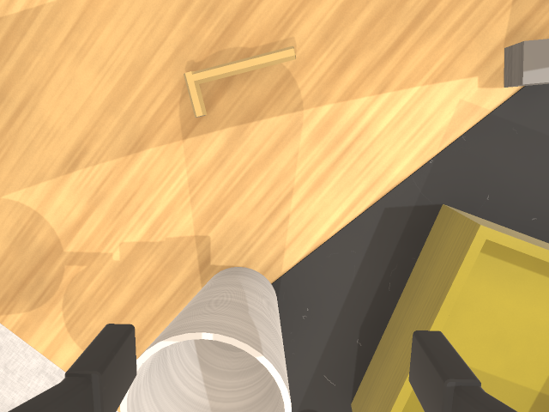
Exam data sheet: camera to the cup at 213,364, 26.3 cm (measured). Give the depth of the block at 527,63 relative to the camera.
That's 23.6 cm.
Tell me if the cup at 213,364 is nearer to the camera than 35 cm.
yep
